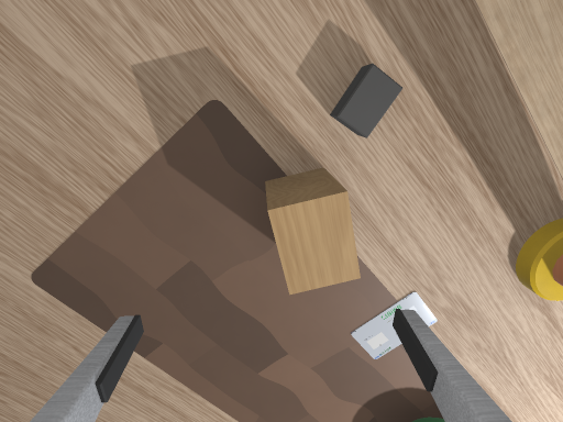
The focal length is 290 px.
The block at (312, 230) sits 19.9 centimeters from the camera.
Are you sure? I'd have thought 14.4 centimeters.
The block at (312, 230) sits 19.9 centimeters from the camera.
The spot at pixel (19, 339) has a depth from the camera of 30.1 centimeters.
